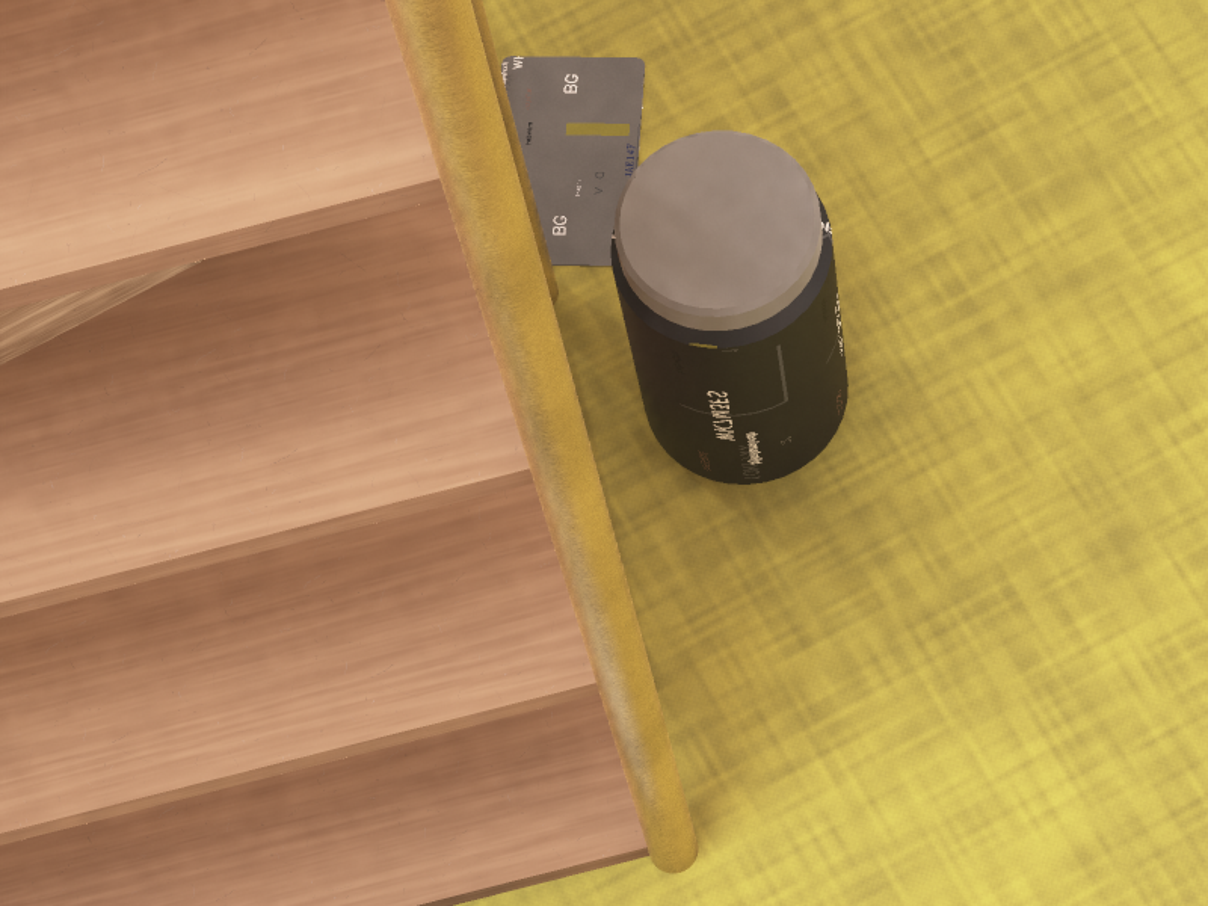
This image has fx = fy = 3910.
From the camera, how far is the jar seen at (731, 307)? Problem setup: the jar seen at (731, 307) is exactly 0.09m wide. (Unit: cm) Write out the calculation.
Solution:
Physical size = 9.0 cm, as given
Edge pixels: (626, 322), (836, 292)
Size in the image = sqrt((836 - 626)^2 + (322 - 292)^2) = 212 px
Depth = focal length * physical size / size in the image = 3910 * 9.0 / 212 = 166.0 cm
